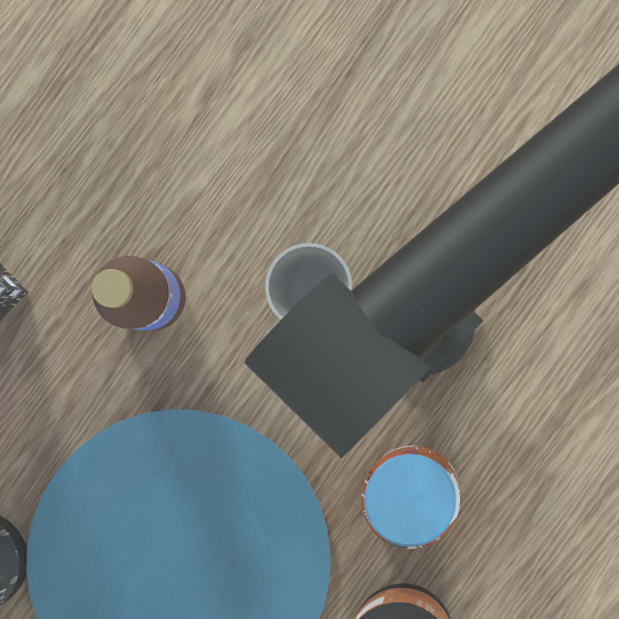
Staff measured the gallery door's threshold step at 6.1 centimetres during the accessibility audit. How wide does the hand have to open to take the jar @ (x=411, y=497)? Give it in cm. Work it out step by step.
Distance ≈ 181.5 cm
Edge pixels: (361, 496), (459, 496)
Apparent size = 459 − 361 = 98 px
Focal length ≈ 2210 px
Physical size = distance × apparent size ÷ focal length = 181.5 × 98 ÷ 2210 = 8.0 cm
